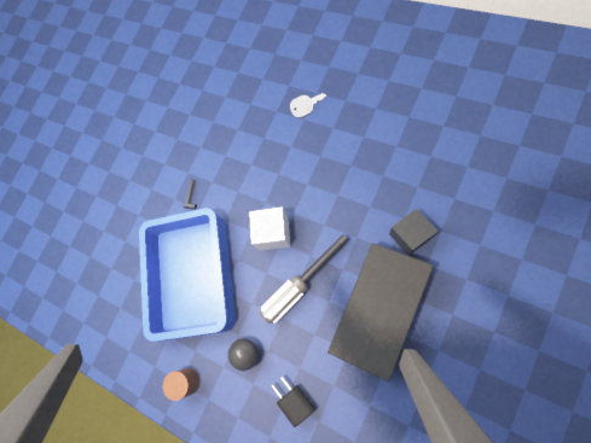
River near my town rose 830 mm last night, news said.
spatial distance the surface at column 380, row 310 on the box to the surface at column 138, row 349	285 mm
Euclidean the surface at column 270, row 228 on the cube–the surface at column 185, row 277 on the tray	126 mm
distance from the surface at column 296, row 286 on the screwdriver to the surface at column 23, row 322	377 mm
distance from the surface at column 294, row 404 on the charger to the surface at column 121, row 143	411 mm
